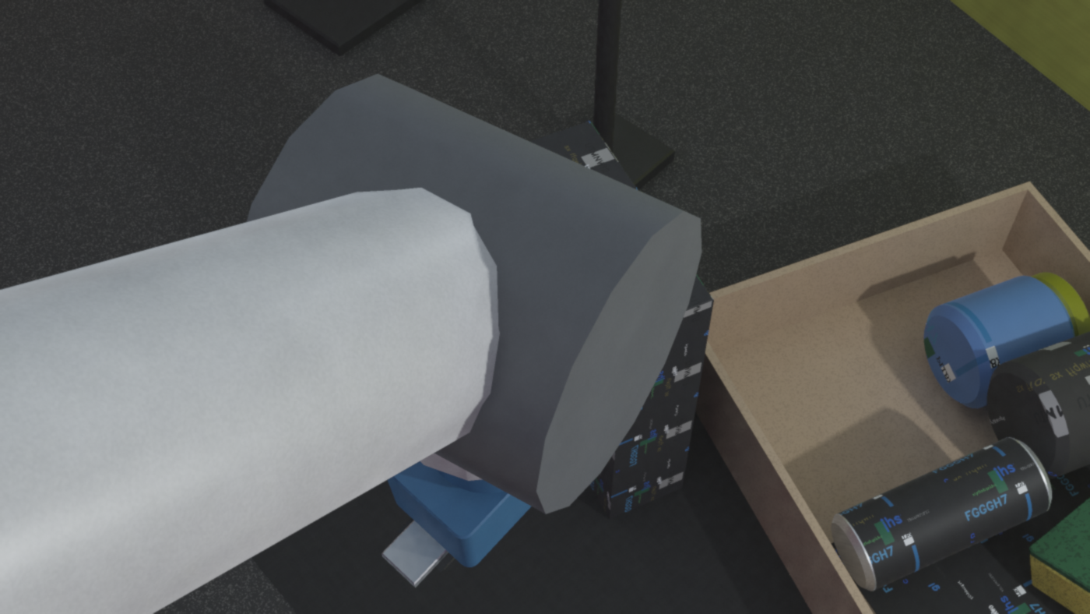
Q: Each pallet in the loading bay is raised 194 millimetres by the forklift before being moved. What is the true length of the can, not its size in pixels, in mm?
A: 140
